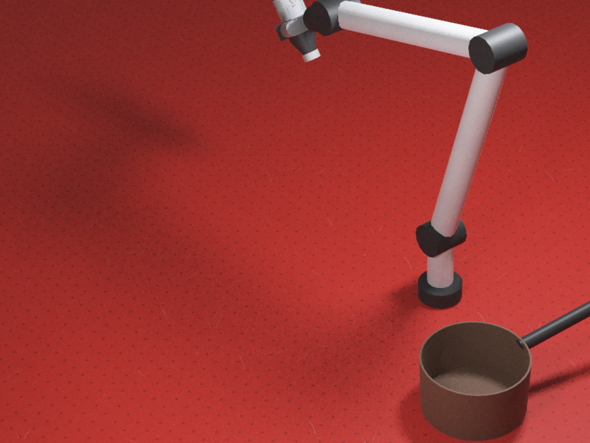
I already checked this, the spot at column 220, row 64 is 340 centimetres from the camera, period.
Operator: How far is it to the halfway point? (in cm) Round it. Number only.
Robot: 170
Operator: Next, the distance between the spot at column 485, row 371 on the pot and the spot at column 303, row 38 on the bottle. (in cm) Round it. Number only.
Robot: 71
